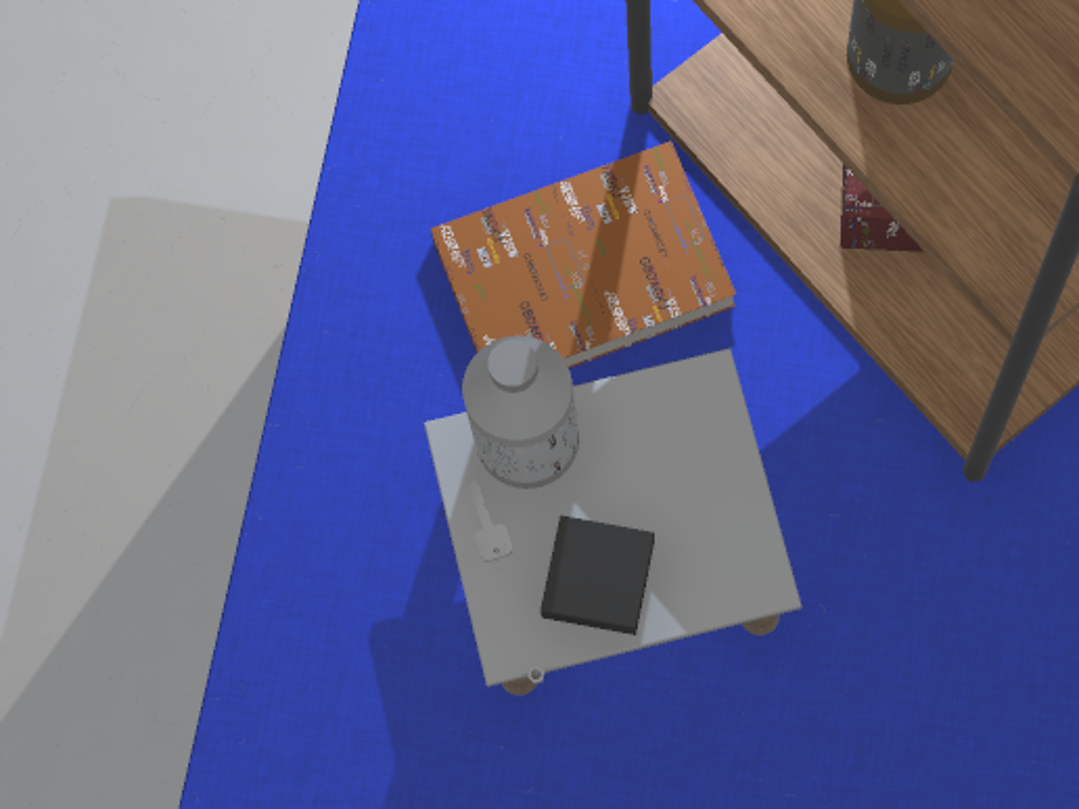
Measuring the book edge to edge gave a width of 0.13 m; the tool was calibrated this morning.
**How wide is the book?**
0.13 m

